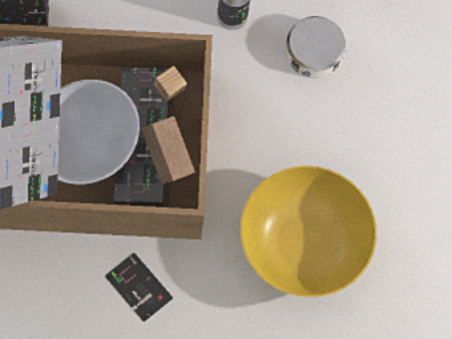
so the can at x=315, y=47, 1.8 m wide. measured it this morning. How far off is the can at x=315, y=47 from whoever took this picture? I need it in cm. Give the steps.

1.8 m can't be right, so I'll go by the picture.
Actual span ≈ 8.4 cm
Opposite edges: (286, 46), (344, 46)
Span in the image = 344 - 286 = 58 px
Focal length ≈ 1610 px
Distance = focal length * actual span / span in the image = 1610 * 8.4 / 58 = 233.2 cm
